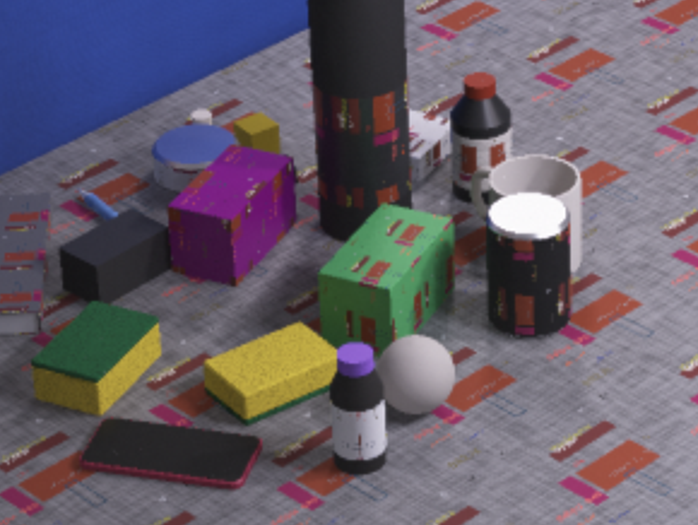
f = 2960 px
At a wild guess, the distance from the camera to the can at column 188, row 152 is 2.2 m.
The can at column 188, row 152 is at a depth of 2.85 m.
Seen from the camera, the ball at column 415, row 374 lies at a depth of 2.48 m.
